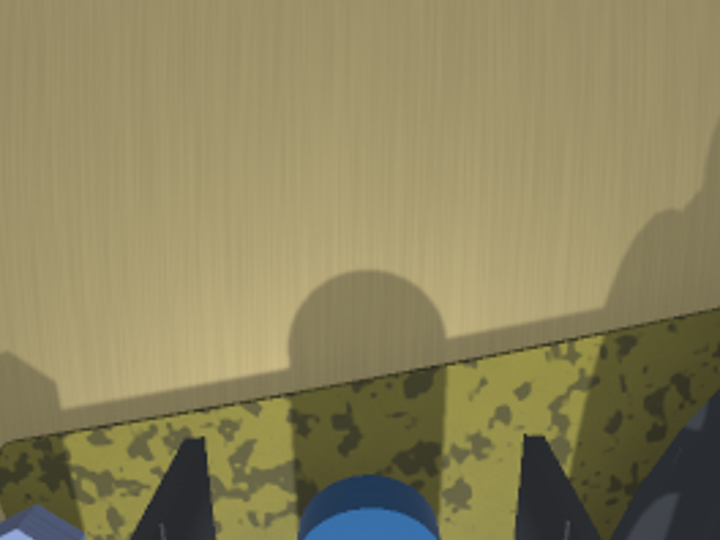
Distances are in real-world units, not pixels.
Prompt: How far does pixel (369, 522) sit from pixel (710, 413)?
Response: 10.1 cm

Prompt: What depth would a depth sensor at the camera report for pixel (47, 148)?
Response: 18.6 cm

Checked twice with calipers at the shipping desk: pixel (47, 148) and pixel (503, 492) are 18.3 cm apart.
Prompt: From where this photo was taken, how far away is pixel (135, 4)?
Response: 19.5 cm

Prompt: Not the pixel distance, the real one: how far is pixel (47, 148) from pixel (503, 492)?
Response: 18.3 cm

